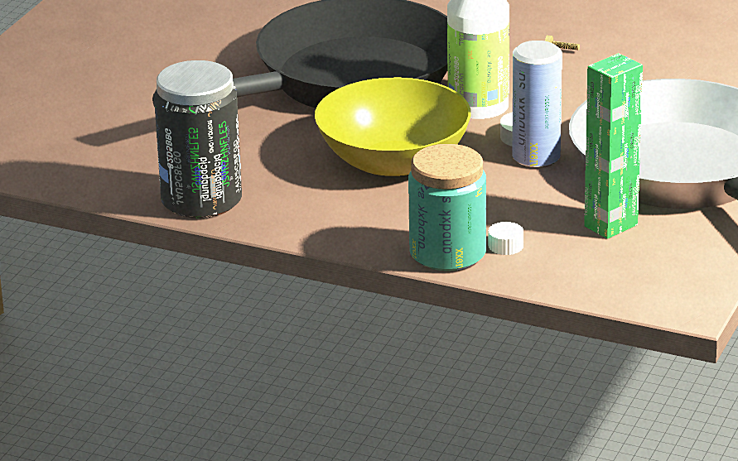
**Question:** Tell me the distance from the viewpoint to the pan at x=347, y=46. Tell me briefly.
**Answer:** The depth of the pan at x=347, y=46 is 3.28 m.

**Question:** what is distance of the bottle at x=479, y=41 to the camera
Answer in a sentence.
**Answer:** The distance from the camera to the bottle at x=479, y=41 is 3.07 m.

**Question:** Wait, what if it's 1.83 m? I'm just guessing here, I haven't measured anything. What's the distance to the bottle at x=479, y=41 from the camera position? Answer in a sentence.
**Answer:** The camera sees the bottle at x=479, y=41 at a depth of 3.07 m.

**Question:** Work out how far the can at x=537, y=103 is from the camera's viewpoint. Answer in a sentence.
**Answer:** The camera sees the can at x=537, y=103 at a depth of 2.97 m.

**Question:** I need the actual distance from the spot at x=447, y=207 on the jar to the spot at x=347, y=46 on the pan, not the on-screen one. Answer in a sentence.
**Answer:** From the spot at x=447, y=207 on the jar to the spot at x=347, y=46 on the pan it is 0.53 m.

